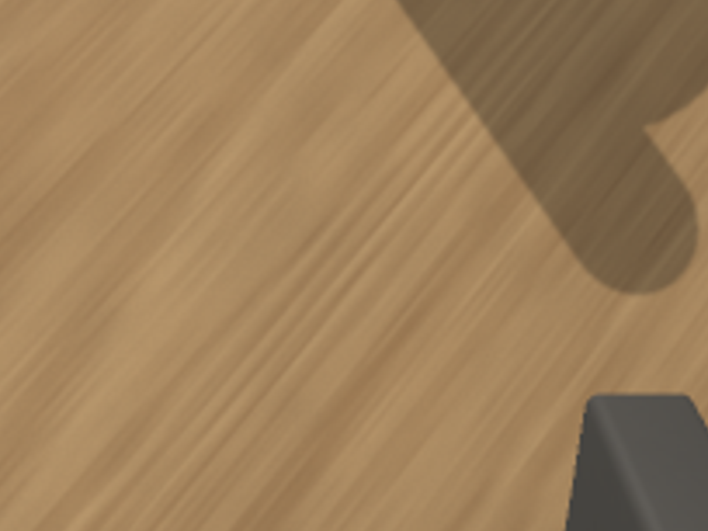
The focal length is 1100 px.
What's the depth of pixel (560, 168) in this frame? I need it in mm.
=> 268 millimeters
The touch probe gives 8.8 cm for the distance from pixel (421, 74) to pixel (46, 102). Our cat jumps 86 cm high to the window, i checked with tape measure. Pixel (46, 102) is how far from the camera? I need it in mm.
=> 237 millimeters
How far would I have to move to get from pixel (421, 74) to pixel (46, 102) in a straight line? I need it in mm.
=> 88 millimeters
